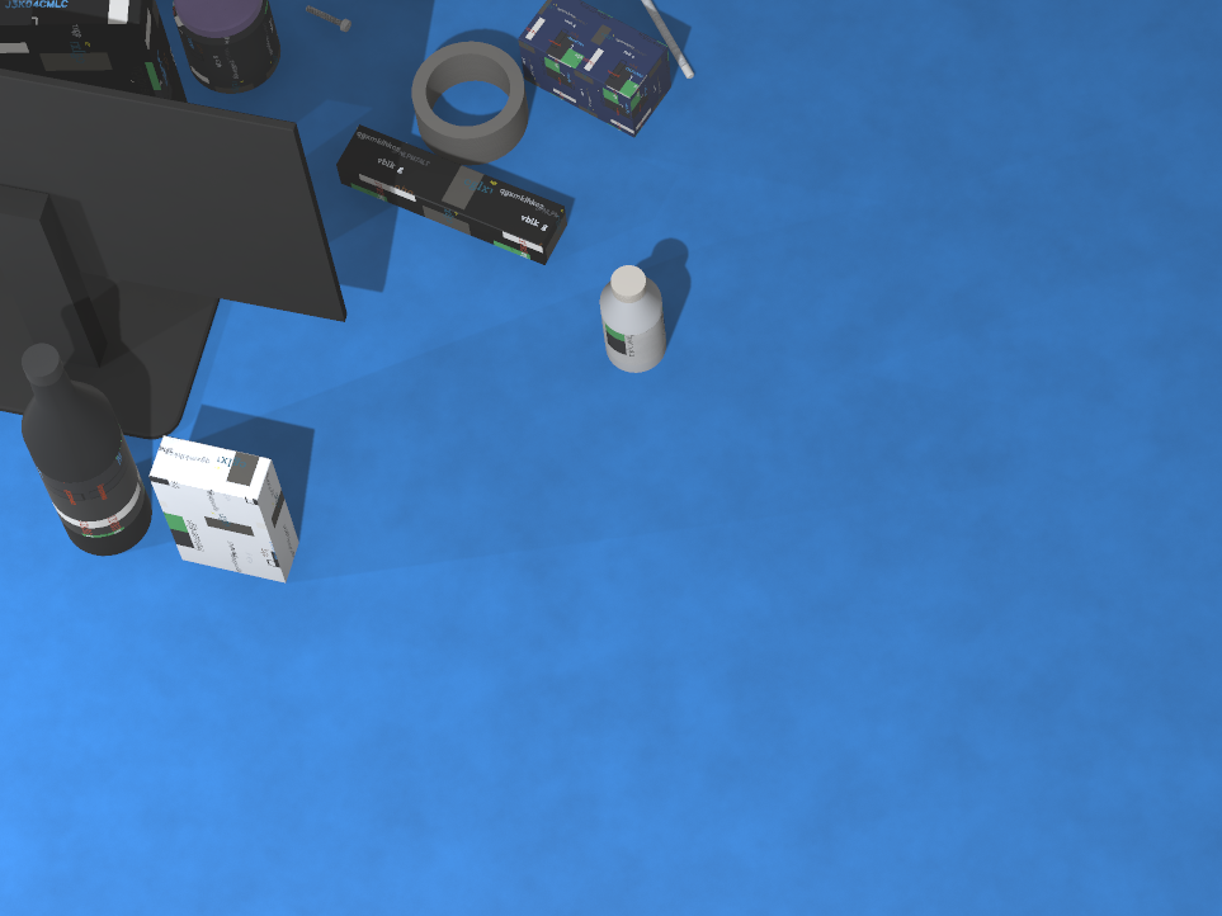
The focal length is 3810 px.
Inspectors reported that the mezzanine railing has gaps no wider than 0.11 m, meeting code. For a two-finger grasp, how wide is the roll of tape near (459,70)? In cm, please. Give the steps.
Depth: about 341.6 cm
Edges: (415, 114), (525, 92)
Size in the image = sqrt((525 - 415)^2 + (114 - 92)^2) = 112 px
Real size = depth * size in the image / focal length = 341.6 * 112 / 3810 = 10.0 cm
